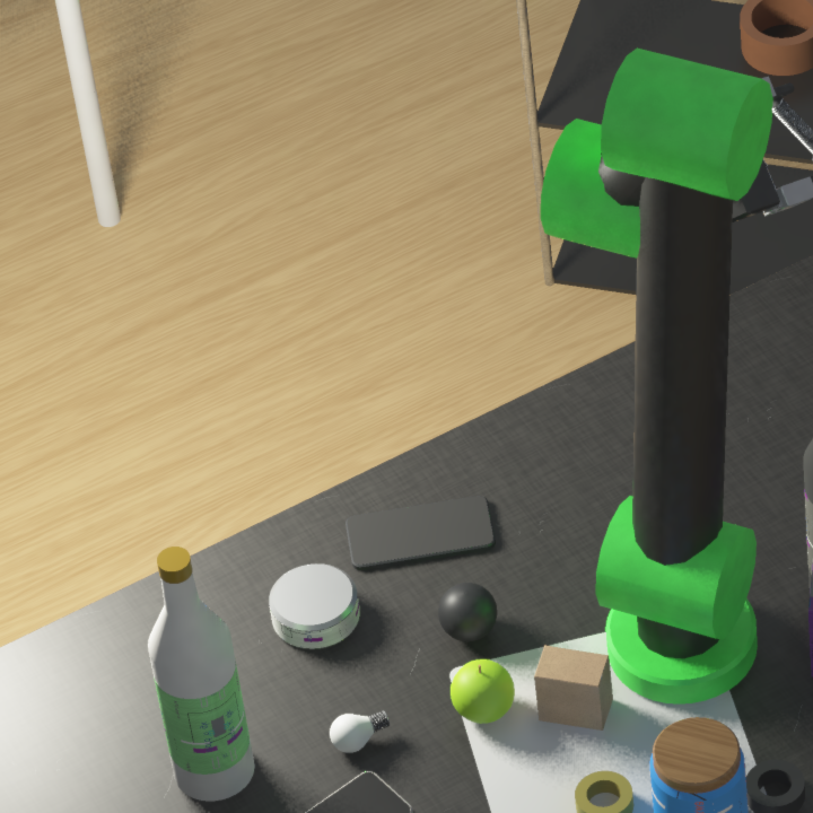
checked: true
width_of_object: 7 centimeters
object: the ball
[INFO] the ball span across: 7 centimeters
